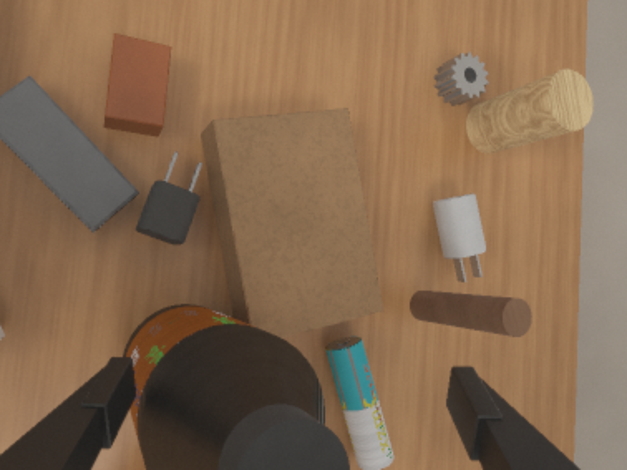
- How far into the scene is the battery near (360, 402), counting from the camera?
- approximately 26.9 cm
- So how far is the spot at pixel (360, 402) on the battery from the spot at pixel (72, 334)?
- approximately 15.3 cm
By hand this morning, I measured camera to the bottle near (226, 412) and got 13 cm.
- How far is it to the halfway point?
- 6.5 cm
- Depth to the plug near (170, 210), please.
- approximately 22.4 cm
